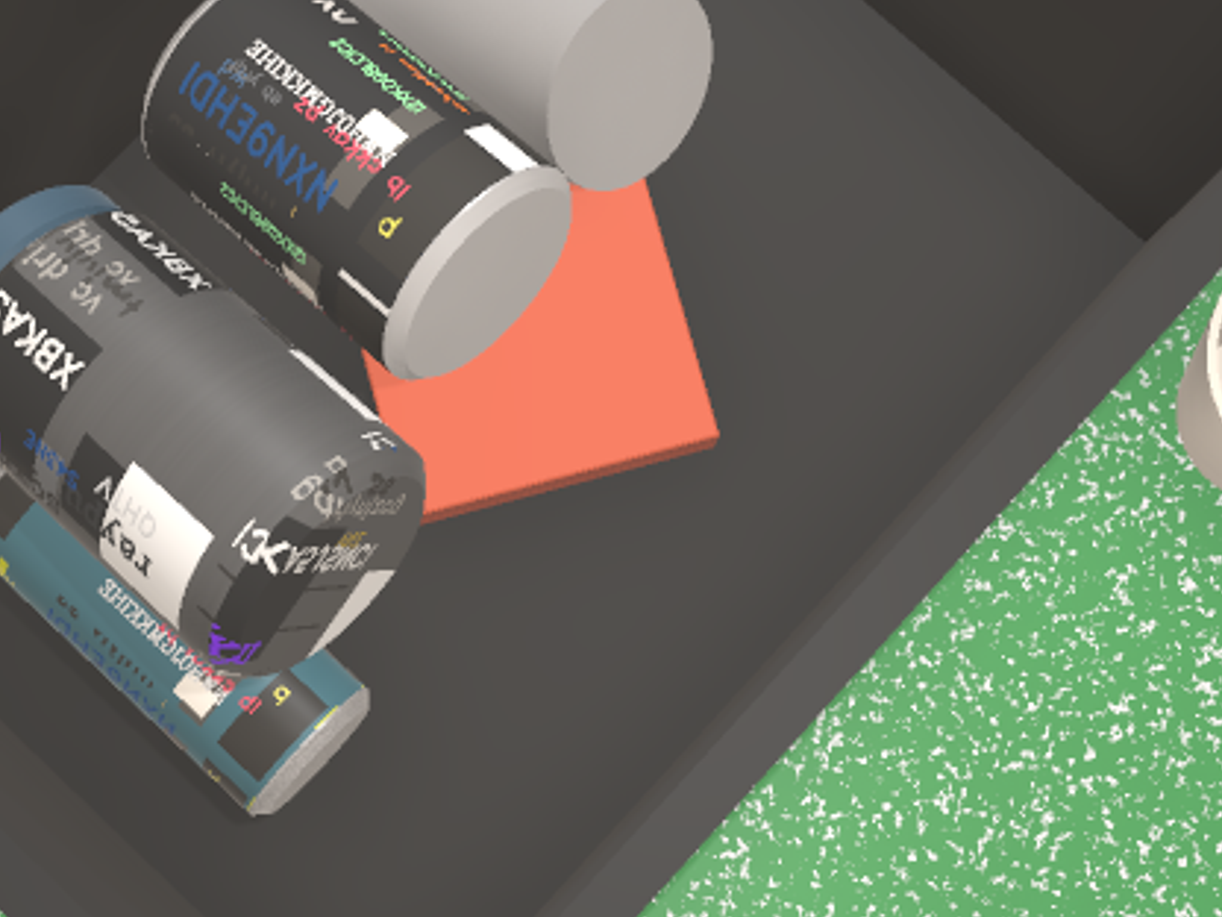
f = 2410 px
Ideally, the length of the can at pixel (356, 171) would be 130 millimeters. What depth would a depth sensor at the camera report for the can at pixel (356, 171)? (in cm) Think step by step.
Physical size: about 12.5 cm
Endpoints: (189, 22), (521, 312)
Size in the image = sqrt((521 - 189)^2 + (312 - 22)^2) = 441 px
Distance = focal length * physical size / size in the image = 2410 * 12.5 / 441 = 68.3 cm
